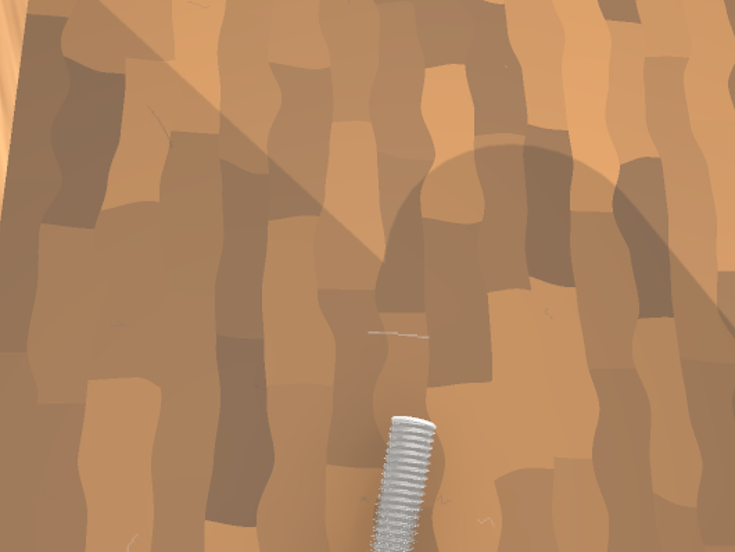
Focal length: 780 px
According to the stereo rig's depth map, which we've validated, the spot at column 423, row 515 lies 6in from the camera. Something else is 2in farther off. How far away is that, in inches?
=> That would be 8in.
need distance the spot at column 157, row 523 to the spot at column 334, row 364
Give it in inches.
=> It comes to 2in.
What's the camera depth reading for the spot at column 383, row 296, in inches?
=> That's 6in.
